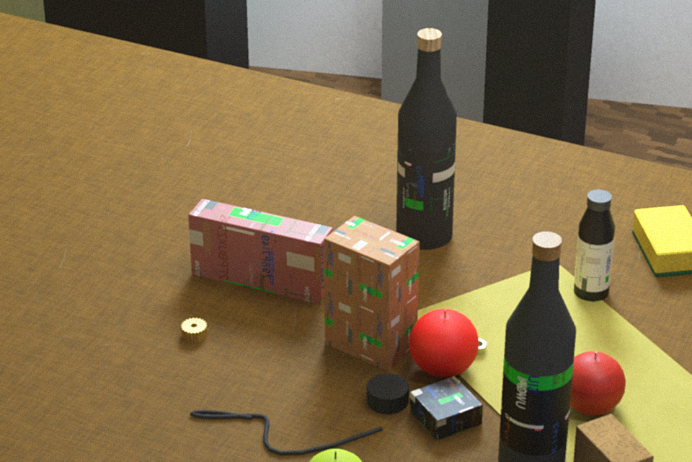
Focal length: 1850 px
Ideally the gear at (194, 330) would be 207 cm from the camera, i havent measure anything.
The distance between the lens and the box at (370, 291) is 219 cm.
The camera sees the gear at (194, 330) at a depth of 228 cm.
